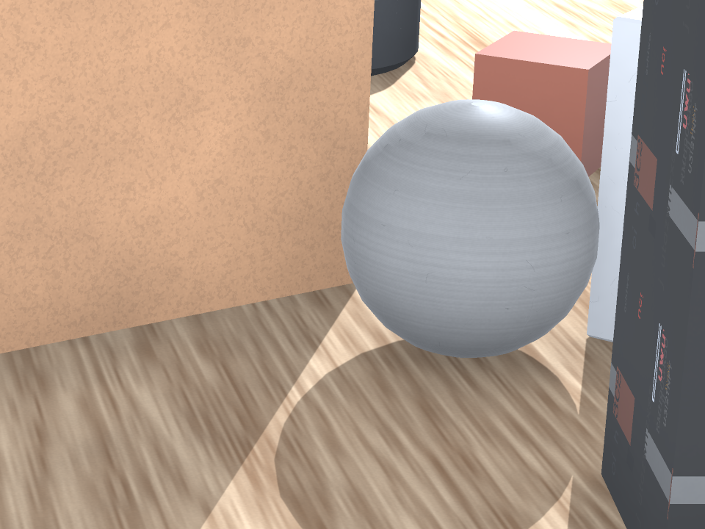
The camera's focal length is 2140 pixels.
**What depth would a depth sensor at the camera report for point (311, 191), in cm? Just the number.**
59.2

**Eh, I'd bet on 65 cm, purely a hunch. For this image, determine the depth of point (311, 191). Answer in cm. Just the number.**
59.2

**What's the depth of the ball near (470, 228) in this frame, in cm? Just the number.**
52.2

